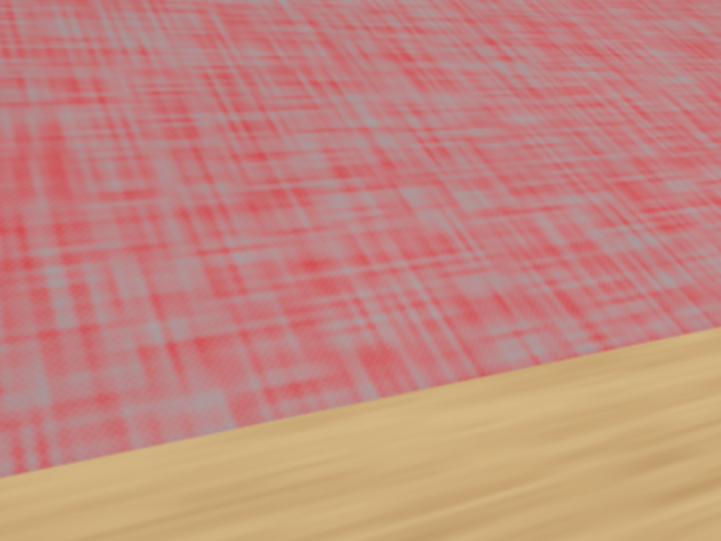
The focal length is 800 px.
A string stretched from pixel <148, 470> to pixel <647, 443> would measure 12 cm.
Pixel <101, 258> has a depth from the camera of 20 cm.
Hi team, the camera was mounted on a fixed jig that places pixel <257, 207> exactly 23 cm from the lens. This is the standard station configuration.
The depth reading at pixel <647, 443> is 20.1 cm.
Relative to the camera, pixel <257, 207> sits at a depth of 23 cm.
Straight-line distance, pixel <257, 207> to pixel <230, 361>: 5.8 cm.
